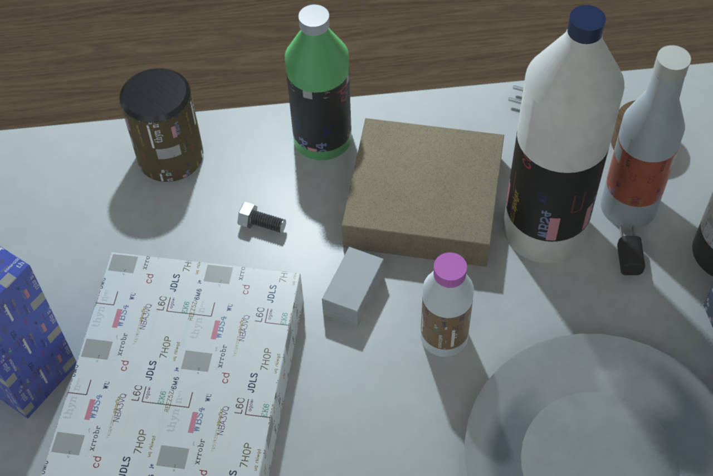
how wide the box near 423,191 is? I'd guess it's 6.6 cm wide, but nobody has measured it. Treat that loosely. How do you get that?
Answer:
Depth ≈ 118.4 cm
Opposite edges: (351, 182), (495, 200)
Apparent size = √((495 - 351)² + (200 - 182)²) = 145 px
Focal length ≈ 1130 px
True size = depth · apparent size / focal length = 118.4 · 145 / 1130 = 15.2 cm
